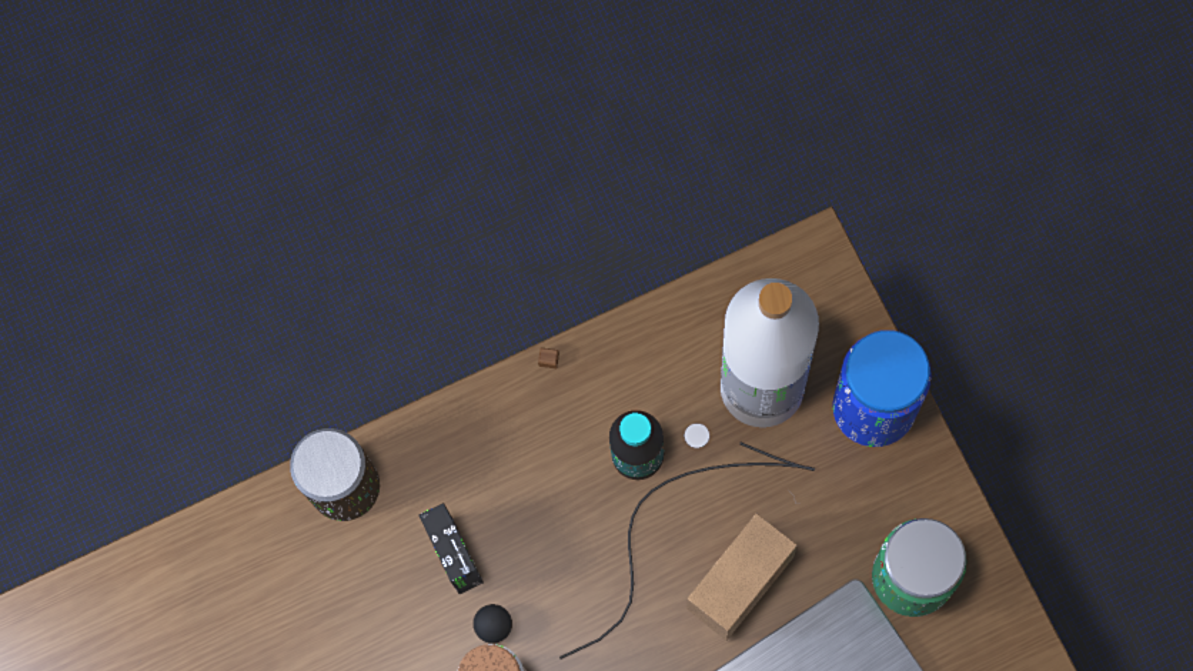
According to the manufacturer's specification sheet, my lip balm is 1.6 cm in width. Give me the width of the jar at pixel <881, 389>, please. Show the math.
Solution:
Distance ~ 198.7 cm
Opposite edges: (841, 375), (922, 402)
Size in the image = sqrt((922 - 841)**2 + (402 - 375)**2) = 85 px
Focal length ~ 2040 px
Actual size = distance * size in the image / focal length = 198.7 * 85 / 2040 = 8.3 cm
